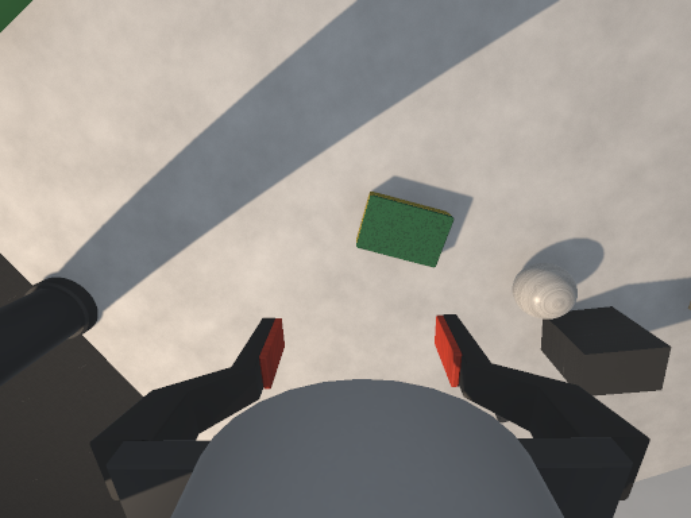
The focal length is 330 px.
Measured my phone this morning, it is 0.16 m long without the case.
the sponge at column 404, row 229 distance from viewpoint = 0.377 m
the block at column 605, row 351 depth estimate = 0.358 m
